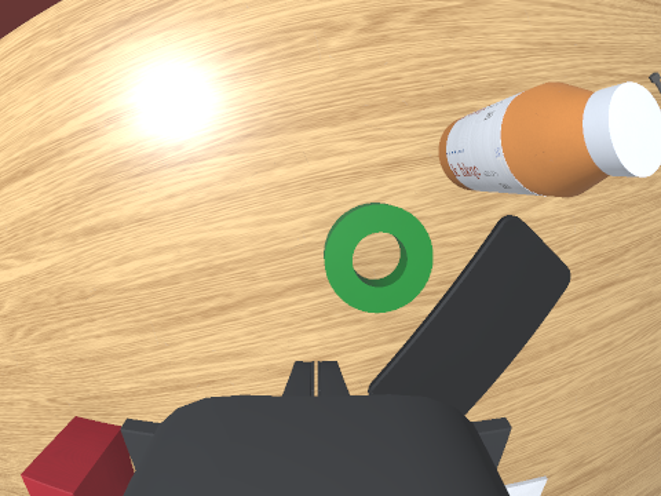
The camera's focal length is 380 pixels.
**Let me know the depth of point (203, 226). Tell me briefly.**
Seen from the camera, point (203, 226) lies at a depth of 228 mm.

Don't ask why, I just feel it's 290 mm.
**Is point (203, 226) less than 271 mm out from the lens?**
Yes

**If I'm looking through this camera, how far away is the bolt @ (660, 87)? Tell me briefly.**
In camera coordinates, the bolt @ (660, 87) has a depth of 216 mm.

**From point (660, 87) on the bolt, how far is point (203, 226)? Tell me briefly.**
Between point (660, 87) on the bolt and point (203, 226), the distance is 378 mm.

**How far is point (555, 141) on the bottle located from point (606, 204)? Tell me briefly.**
A string stretched from point (555, 141) on the bottle to point (606, 204) would measure 180 mm.

